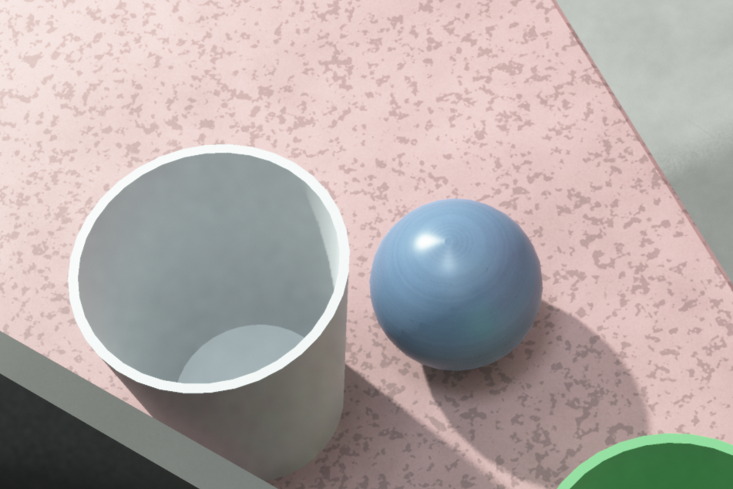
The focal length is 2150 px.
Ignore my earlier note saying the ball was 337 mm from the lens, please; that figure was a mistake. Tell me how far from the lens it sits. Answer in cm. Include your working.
True size ≈ 5.6 cm
Edge pixels: (370, 294), (541, 275)
Apparent size = sqrt((541 - 370)^2 + (294 - 275)^2) = 172 px
Depth = focal length * true size / apparent size = 2150 * 5.6 / 172 = 70.0 cm
